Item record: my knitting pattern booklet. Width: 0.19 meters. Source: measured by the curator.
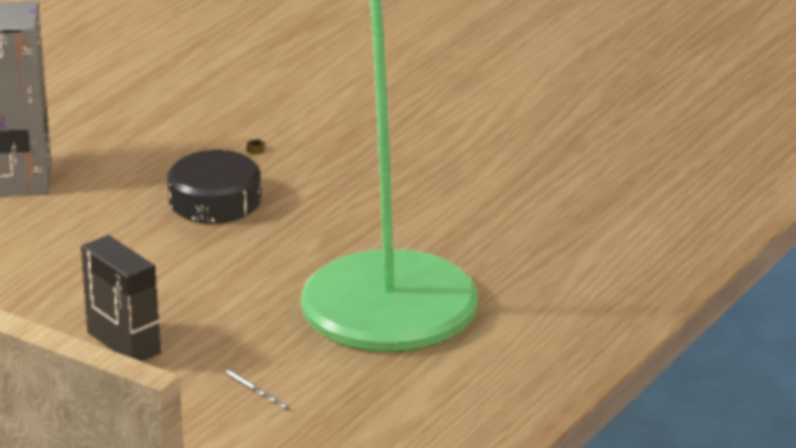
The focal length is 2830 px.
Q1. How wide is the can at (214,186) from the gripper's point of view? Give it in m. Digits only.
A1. 0.08

